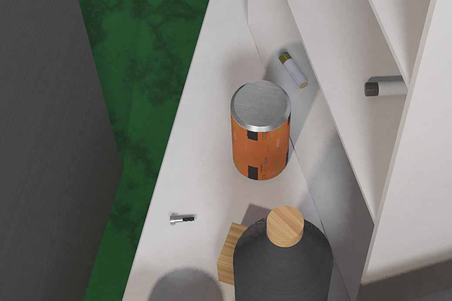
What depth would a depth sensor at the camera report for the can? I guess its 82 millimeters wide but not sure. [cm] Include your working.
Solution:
Real span ≈ 6.4 cm
Opposite edges: (231, 130), (289, 130)
Apparent span = 289 − 231 = 58 px
Focal length ≈ 980 px
Depth = focal length × real span ÷ apparent span = 980 × 6.4 ÷ 58 = 108.1 cm
